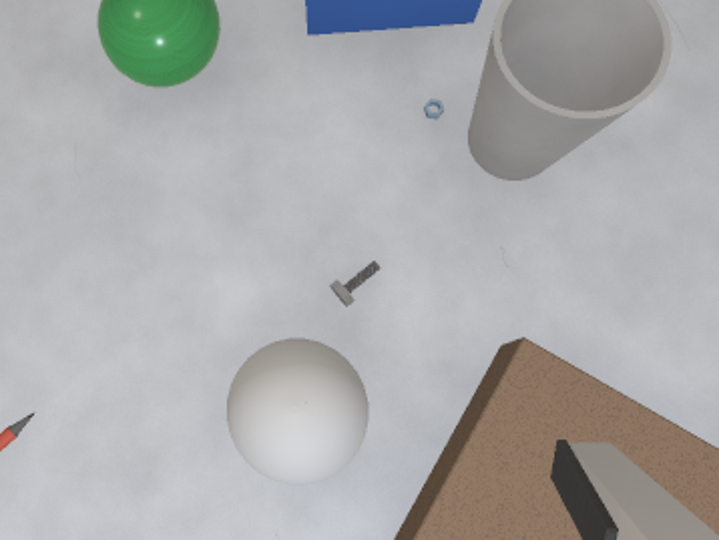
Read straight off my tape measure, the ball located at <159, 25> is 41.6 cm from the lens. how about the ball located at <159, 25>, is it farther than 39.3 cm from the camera Yes.
